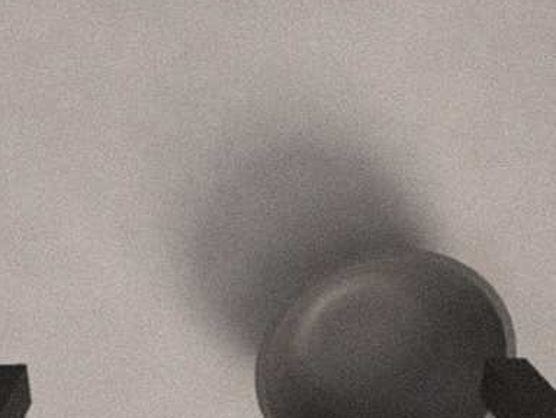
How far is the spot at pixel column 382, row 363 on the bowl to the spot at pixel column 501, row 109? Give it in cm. roughly 9 cm
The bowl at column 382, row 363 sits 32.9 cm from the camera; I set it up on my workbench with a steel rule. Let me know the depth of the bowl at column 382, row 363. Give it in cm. It's 32.9 cm.
